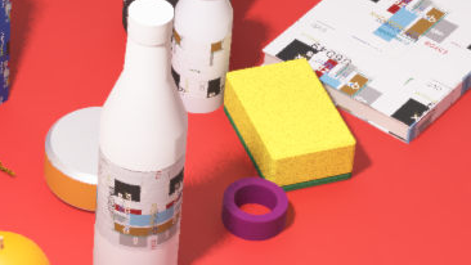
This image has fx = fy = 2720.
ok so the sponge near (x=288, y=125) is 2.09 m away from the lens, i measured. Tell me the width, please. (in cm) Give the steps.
Depth = 209.0 cm (as stated)
Opposite edges: (244, 149), (331, 102)
Span in the image = sqrt((331 - 244)**2 + (149 - 102)**2) = 99 px
Physical span = depth * span in the image / focal length = 209.0 * 99 / 2720 = 7.6 cm
